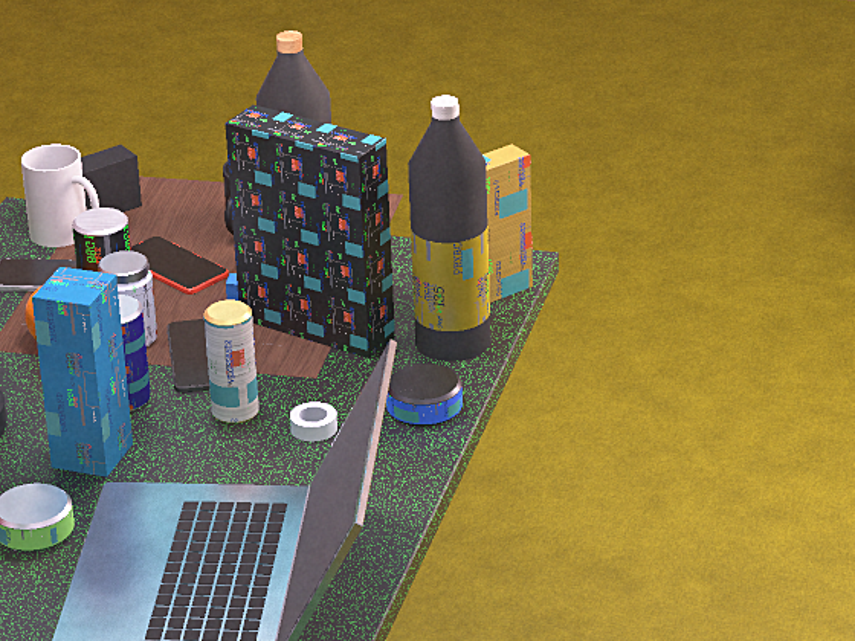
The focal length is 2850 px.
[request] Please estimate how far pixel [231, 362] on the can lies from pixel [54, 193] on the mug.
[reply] about 0.5m
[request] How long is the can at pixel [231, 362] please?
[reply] about 0.14m
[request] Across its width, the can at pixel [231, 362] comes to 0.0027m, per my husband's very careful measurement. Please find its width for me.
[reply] I think there's been a mix-up: it looks like 0.05m, not 0.0027m.
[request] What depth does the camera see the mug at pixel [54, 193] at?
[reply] about 3.53m
